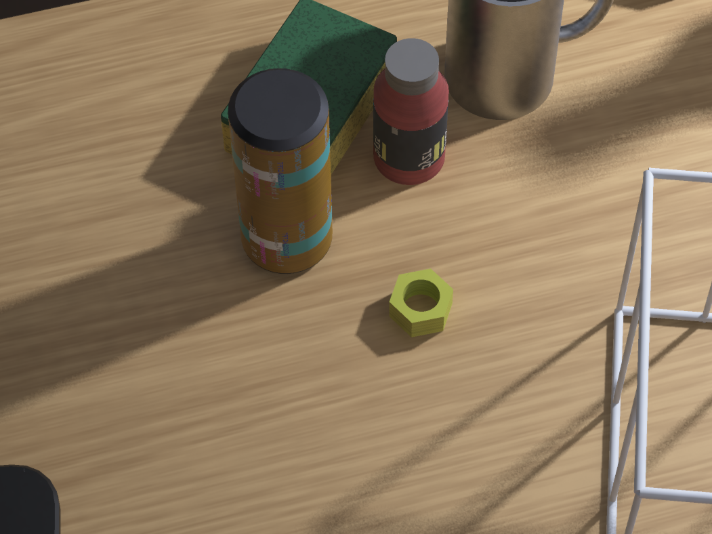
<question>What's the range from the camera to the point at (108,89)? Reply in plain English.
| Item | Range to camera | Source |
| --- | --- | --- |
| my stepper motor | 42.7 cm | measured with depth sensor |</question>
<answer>123.4 cm from the camera.</answer>
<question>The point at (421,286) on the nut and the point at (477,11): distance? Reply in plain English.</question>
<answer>About 15.9 cm apart.</answer>
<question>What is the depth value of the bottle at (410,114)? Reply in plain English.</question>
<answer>The camera is 113.8 cm from the bottle at (410,114).</answer>
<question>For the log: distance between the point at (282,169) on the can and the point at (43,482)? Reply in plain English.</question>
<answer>roughly 21.2 cm</answer>
